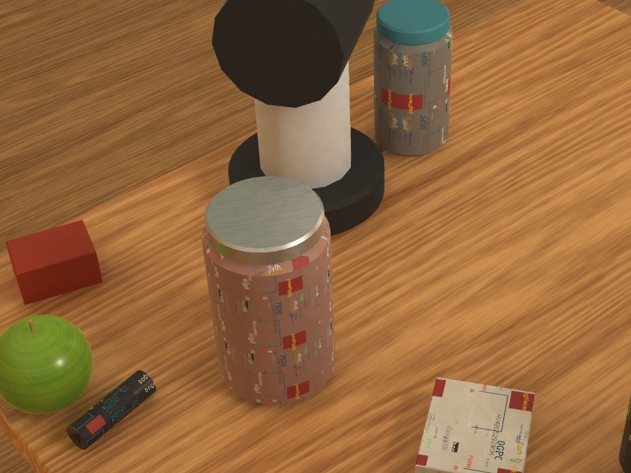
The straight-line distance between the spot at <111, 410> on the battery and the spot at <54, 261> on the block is 16 centimeters.
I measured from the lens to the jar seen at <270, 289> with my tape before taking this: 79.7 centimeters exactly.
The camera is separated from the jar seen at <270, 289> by 79.7 centimeters.
